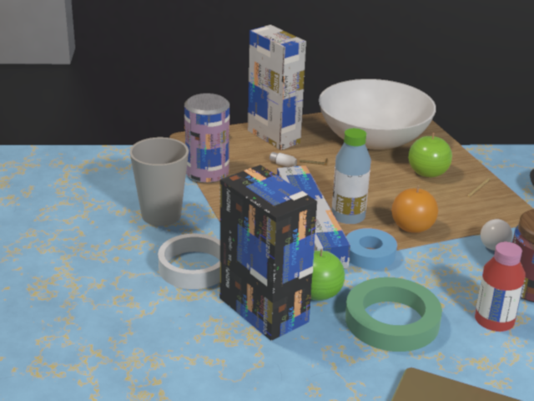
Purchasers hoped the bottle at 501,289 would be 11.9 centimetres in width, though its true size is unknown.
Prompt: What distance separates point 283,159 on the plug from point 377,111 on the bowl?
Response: 24.1 centimetres

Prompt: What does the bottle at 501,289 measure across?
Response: 4.8 centimetres

